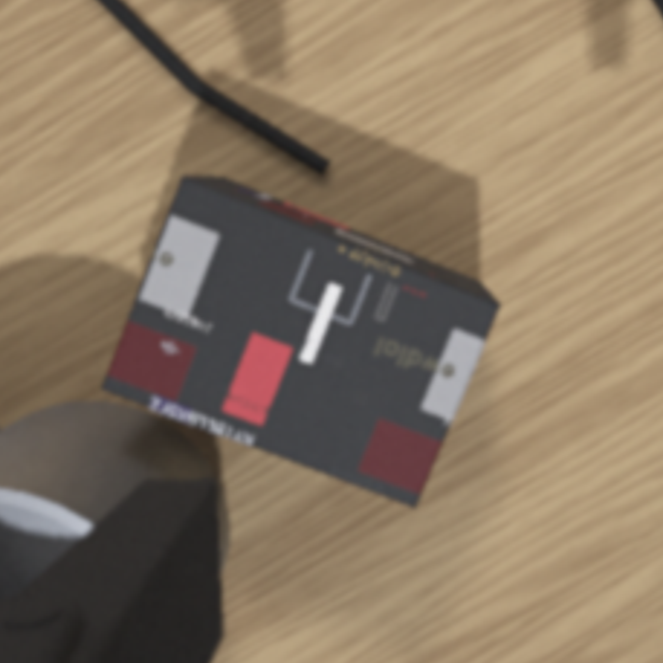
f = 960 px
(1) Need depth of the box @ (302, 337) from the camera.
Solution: It's 0.228m away.
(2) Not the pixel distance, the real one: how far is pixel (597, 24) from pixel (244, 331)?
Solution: approx 0.134m
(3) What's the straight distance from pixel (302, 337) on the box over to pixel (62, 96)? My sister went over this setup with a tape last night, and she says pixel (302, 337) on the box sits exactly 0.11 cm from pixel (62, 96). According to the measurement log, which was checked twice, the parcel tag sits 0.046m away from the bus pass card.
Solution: I think there's been a mix-up: it looks like 0.108m, not 0.11 cm.
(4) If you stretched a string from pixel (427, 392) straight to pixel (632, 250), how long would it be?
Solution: Just about 0.088m.
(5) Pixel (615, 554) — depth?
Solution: I'd say 0.288m.
